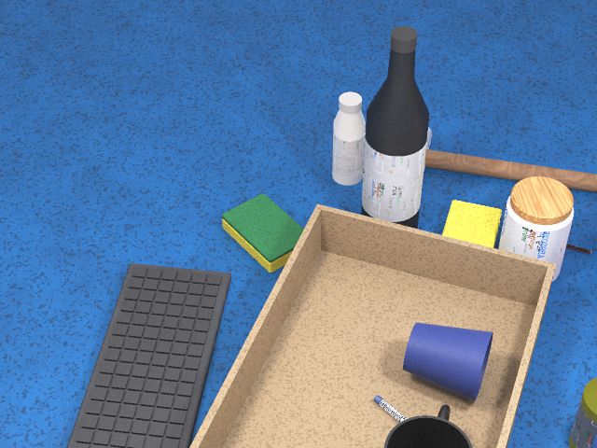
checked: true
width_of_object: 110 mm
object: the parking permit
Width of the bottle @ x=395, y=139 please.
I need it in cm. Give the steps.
Distance from the camera ≈ 129.7 cm
Edges: (365, 122), (427, 129)
Size in pixels = sqrt((427 - 365)^2 + (129 - 122)^2) = 62 px
Focal length ≈ 1080 px
Real size = distance from the camera * size in pixels / focal length = 129.7 * 62 / 1080 = 7.4 cm
